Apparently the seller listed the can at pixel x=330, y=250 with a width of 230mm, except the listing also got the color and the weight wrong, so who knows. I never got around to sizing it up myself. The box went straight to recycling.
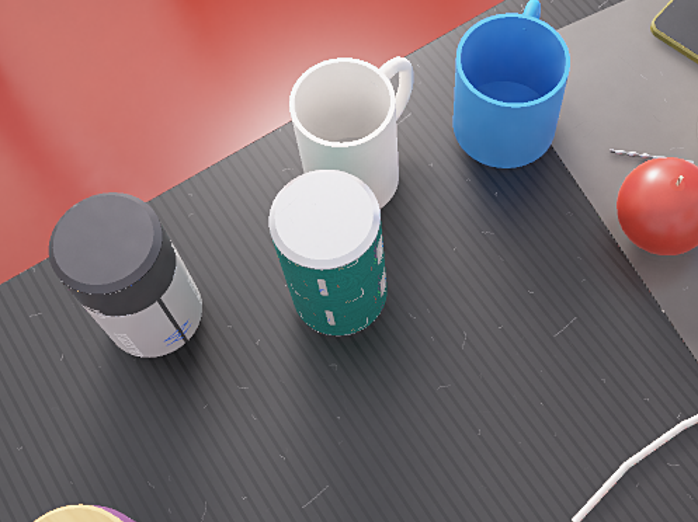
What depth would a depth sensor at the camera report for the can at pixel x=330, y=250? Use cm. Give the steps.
Physical size ≈ 6.3 cm
Edge pixels: (278, 257), (383, 248)
Size in the image = √((383 - 278)² + (257 - 248)²) = 105 px
Focal length ≈ 970 px
Distance = focal length · physical size / size in the image = 970 · 6.3 / 105 = 58.2 cm
